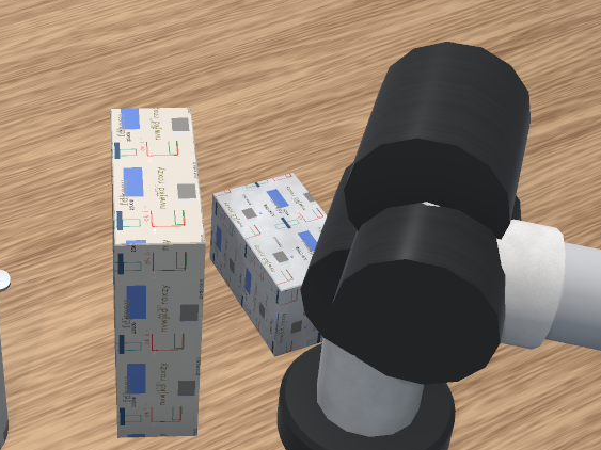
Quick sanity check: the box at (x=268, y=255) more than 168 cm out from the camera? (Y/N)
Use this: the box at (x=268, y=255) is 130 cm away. N
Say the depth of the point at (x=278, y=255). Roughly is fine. Around 130 cm
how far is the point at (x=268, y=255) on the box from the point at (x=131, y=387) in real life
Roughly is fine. Around 20 cm
